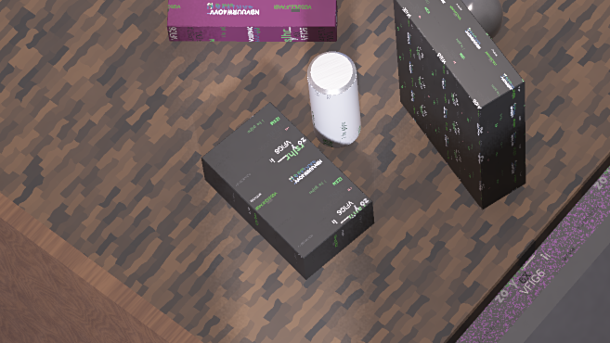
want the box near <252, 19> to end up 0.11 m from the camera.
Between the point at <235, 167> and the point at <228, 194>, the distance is 0.03 m.
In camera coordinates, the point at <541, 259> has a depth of 5.46 m.
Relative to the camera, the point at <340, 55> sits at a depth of 4.4 m.
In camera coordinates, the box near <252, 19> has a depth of 4.54 m.
